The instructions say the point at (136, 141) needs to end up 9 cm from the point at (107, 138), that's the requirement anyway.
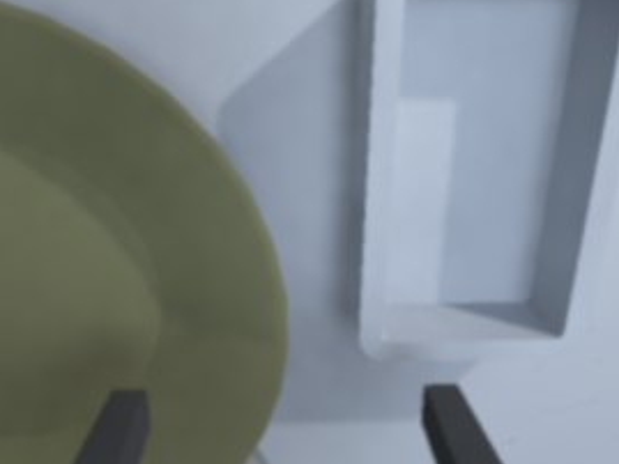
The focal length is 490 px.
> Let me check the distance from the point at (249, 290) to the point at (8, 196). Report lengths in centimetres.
8.6
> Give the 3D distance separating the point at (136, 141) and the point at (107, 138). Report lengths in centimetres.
1.1
